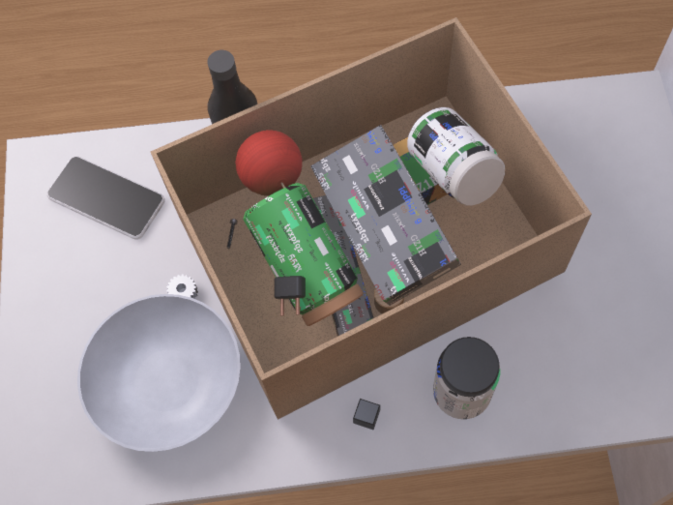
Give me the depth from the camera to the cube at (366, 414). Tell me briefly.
I'd say 1110 millimetres.
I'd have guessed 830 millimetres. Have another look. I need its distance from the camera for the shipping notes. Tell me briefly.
Roughly 1110 millimetres from the viewpoint.
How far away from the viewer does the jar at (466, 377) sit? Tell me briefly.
It's roughly 1043 millimetres from the lens.
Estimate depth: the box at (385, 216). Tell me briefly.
Maybe 1108 millimetres.
